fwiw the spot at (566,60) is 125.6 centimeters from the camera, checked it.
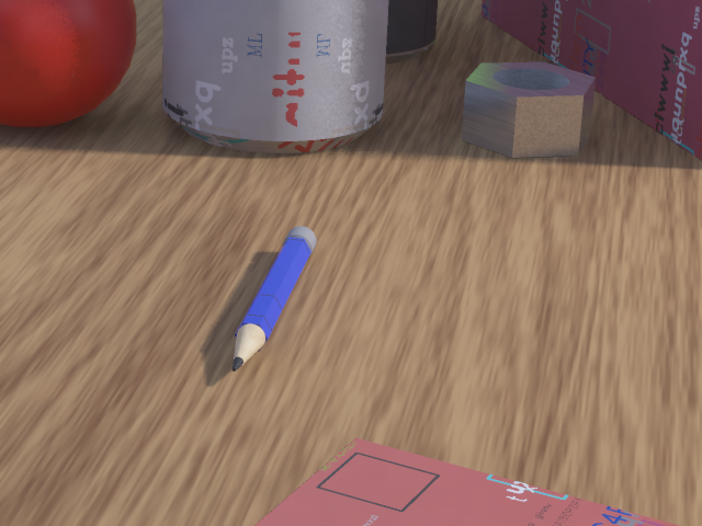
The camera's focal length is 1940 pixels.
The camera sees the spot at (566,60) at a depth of 125.6 centimeters.
